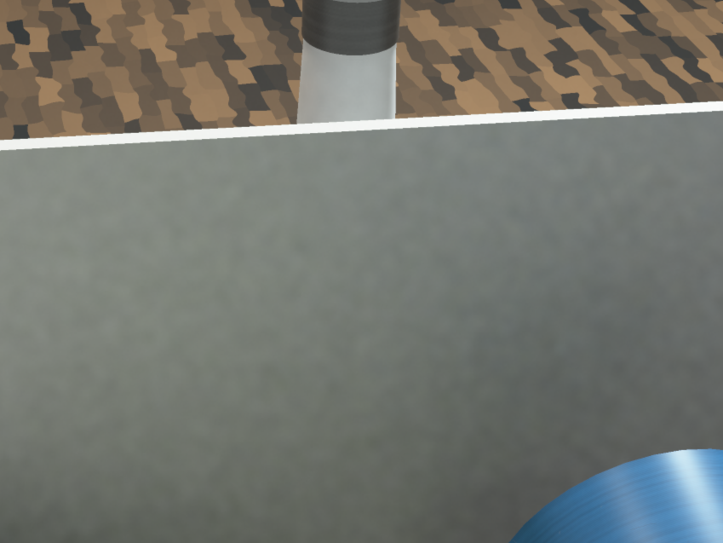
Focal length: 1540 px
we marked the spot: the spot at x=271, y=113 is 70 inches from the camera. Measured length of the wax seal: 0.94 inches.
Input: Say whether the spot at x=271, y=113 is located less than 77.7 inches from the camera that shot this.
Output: yes
